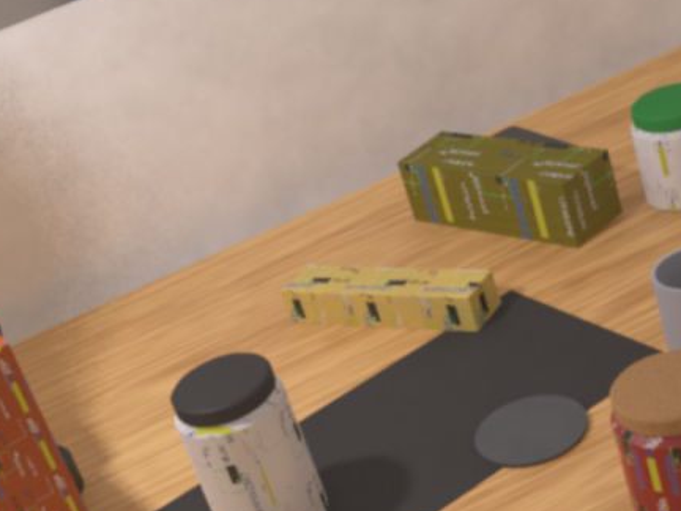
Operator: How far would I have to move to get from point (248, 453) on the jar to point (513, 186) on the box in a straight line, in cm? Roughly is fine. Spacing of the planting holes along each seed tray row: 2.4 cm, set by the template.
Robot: 45 cm.
